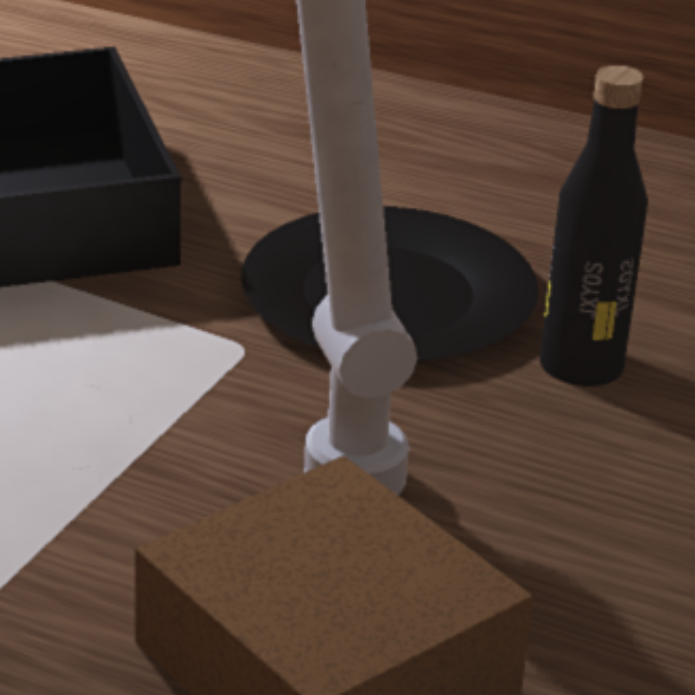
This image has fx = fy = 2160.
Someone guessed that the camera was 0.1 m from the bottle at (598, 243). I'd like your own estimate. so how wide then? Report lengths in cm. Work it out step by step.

Distance ≈ 147.9 cm
Endpoints: (558, 219), (642, 231)
Span in the image = sqrt((642 - 558)^2 + (231 - 219)^2) = 85 px
Real span = distance * span in the image / focal length = 147.9 * 85 / 2160 = 5.8 cm
